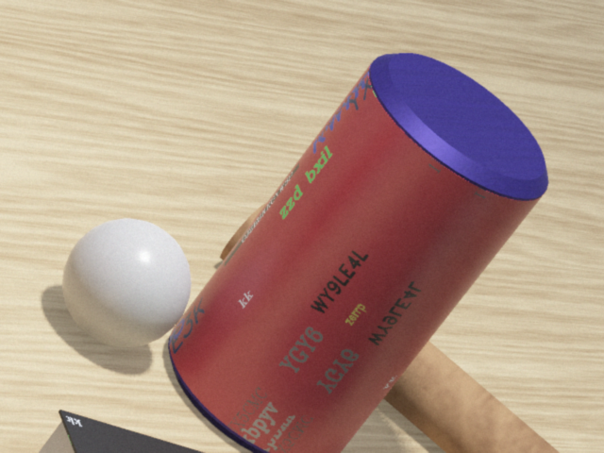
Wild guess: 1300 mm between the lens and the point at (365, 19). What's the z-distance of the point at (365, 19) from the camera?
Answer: ~1480 mm.
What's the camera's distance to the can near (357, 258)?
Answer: ~1107 mm.
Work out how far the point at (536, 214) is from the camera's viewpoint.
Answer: ~1426 mm.
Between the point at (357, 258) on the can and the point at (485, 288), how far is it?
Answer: ~243 mm.
